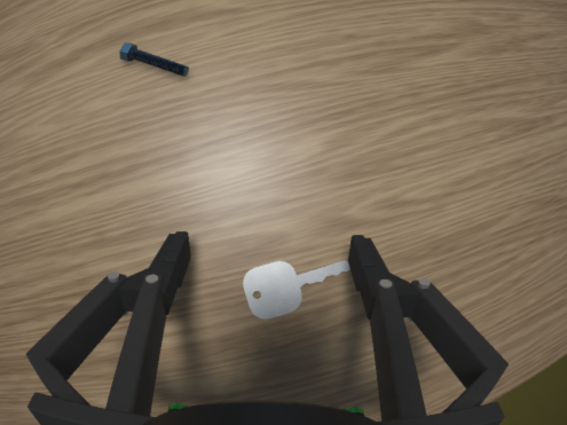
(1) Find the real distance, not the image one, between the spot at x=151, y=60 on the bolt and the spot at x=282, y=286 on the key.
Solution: 13.2 cm
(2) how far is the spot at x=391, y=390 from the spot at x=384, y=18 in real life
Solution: 19.1 cm
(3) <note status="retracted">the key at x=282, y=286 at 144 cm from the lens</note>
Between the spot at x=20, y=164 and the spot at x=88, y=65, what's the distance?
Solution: 6.8 cm
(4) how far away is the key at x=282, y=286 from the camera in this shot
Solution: 16.9 cm
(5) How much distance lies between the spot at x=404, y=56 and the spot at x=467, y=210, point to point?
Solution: 9.2 cm
